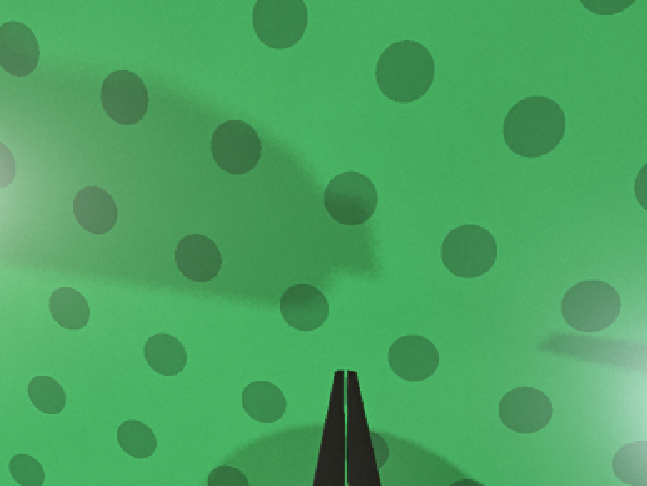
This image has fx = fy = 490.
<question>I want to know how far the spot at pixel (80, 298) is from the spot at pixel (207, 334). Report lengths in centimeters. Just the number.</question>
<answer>4.6</answer>
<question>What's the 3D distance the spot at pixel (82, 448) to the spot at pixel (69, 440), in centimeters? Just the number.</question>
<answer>0.6</answer>
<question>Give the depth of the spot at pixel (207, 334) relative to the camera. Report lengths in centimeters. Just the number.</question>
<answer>16.1</answer>
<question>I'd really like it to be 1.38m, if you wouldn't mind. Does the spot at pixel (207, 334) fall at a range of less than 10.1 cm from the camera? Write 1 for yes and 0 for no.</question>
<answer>0</answer>
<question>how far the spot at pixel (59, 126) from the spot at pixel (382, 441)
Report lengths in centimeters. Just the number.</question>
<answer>14.2</answer>
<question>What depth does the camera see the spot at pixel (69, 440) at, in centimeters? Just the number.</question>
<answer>18.1</answer>
